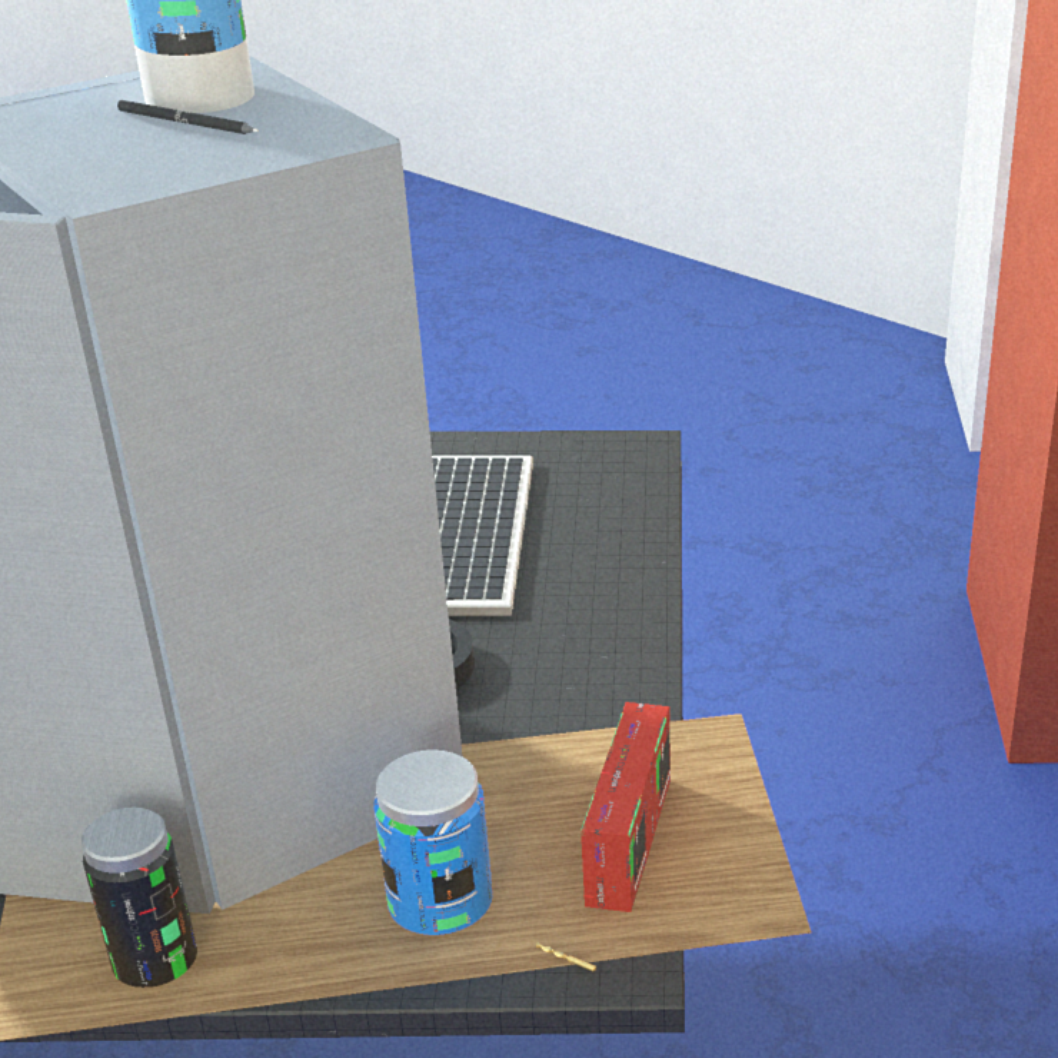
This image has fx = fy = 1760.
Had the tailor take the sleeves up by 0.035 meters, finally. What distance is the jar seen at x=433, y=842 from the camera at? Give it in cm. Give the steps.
True size ≈ 14.5 cm
Opposite edges: (423, 750), (442, 934)
Size in the image = √((442 − 423)² + (934 − 750)²) = 185 px
Distance from the camera = focal length × true size / size in the image = 1760 × 14.5 / 185 = 137.9 cm
